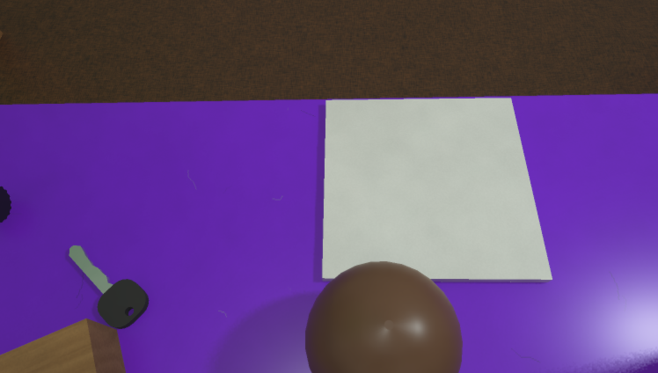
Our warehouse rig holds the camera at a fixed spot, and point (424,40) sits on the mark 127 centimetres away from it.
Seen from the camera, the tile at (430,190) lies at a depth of 18 centimetres.
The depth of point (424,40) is 127 centimetres.
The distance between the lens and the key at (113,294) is 16 centimetres.
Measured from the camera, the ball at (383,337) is 11 centimetres away.
